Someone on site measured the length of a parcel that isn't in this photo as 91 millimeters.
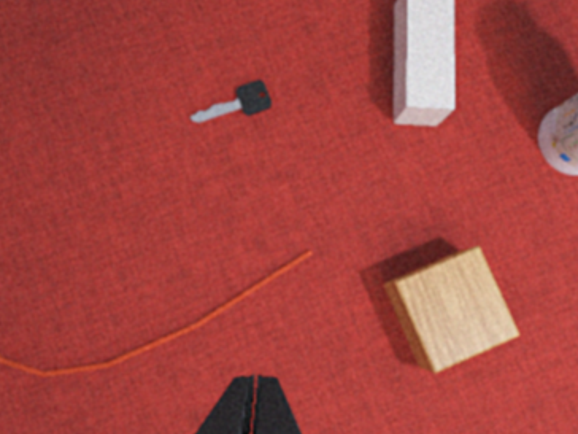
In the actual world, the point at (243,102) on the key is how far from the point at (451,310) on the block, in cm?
17 cm.
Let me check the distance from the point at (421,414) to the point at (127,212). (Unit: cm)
20.6 cm.
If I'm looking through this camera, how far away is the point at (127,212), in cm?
39.1 cm.
